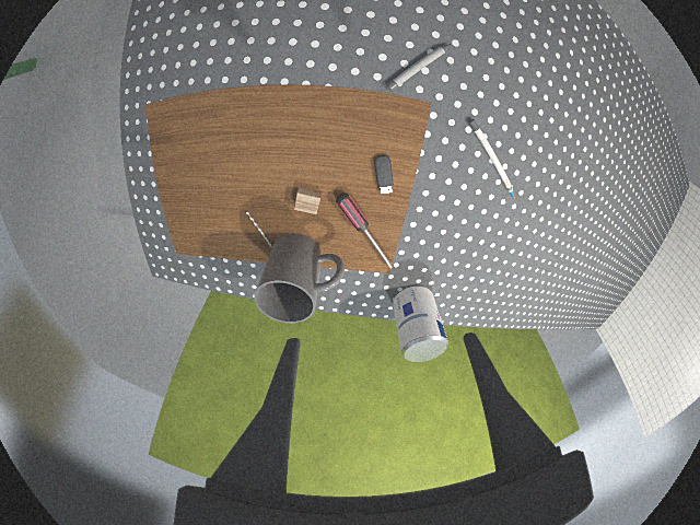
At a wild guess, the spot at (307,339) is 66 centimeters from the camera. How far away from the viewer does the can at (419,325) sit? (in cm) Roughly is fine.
34
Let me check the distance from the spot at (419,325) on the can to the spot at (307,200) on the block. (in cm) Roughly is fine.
23
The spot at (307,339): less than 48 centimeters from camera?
No
